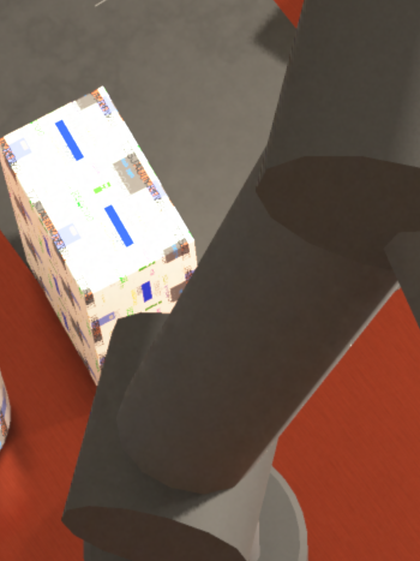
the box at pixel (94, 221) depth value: 4.8 ft.
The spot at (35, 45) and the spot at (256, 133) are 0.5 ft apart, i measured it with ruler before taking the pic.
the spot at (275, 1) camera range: 6 ft.
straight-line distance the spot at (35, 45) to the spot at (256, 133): 0.5 ft.
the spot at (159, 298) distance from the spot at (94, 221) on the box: 0.2 ft.
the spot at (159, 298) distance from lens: 5.3 ft.
